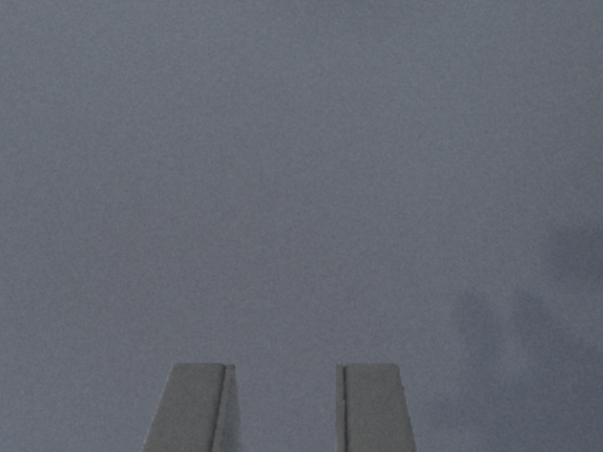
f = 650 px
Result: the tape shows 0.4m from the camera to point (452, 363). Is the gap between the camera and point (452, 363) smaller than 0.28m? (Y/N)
N
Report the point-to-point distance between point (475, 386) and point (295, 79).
0.23m
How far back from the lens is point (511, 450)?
0.44m
